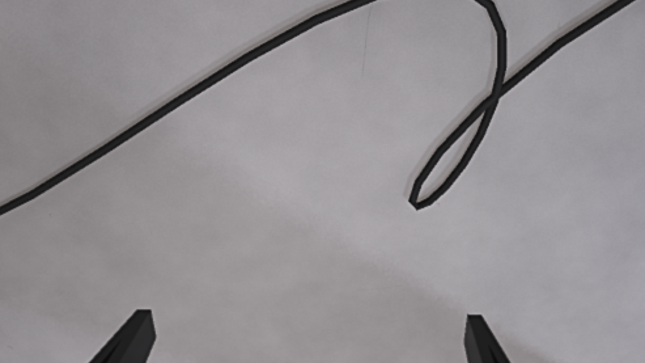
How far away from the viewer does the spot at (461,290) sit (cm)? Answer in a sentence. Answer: Relative to the camera, the spot at (461,290) sits at a depth of 35 centimetres.
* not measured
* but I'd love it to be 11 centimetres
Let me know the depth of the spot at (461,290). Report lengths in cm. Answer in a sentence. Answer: The spot at (461,290) is at a depth of 35 centimetres.
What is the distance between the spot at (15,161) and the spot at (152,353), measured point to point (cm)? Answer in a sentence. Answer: The segment joining the spot at (15,161) and the spot at (152,353) has a length of 15 centimetres.
